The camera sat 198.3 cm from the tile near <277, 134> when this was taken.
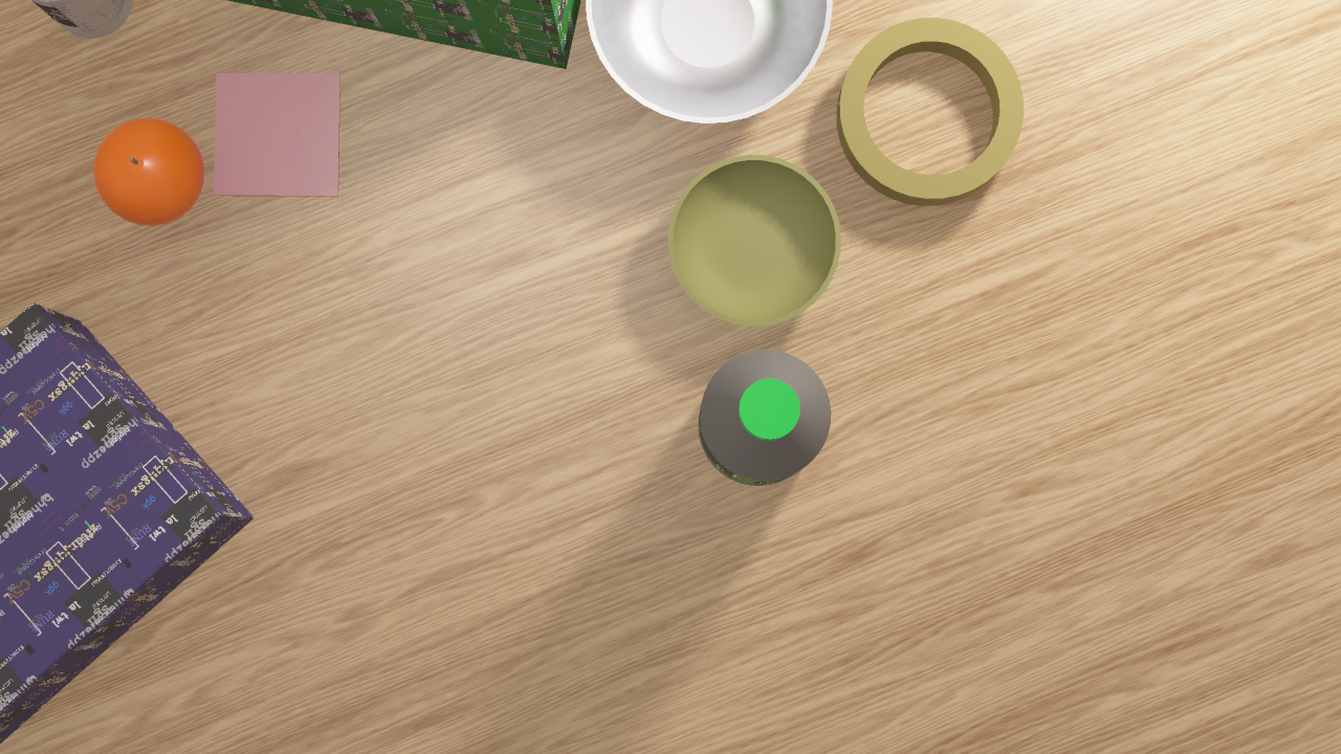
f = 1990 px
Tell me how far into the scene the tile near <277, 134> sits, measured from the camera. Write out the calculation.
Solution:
Depth = 198.3 cm (your figure)
No estimate is needed, so the answer is 198.3 cm.
